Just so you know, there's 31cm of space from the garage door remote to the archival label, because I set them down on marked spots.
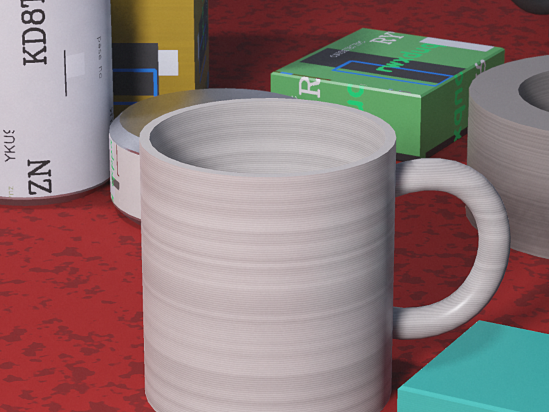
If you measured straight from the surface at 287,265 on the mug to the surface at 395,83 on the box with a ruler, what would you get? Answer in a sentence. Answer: In the real scene, the surface at 287,265 on the mug and the surface at 395,83 on the box are separated by 27.6cm, point to point.
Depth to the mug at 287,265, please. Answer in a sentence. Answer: The range from the camera to the mug at 287,265 is 61.4cm.
